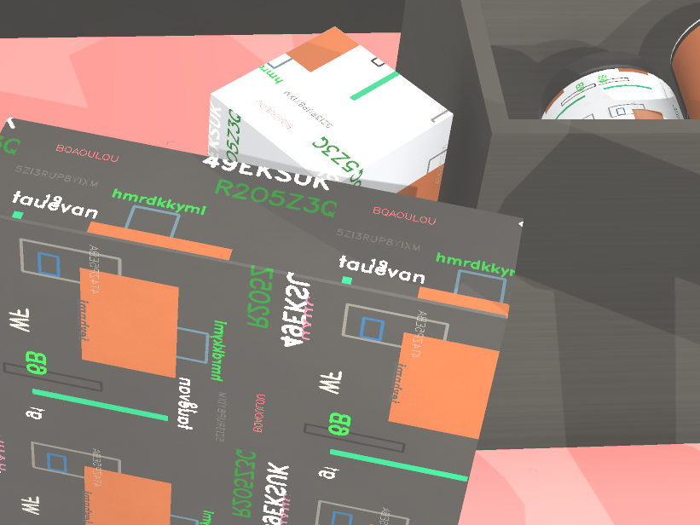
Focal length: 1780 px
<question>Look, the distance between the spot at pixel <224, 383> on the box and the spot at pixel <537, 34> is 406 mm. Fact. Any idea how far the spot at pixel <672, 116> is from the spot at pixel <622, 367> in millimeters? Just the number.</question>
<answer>148</answer>
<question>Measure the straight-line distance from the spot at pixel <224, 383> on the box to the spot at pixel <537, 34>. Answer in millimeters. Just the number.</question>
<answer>406</answer>
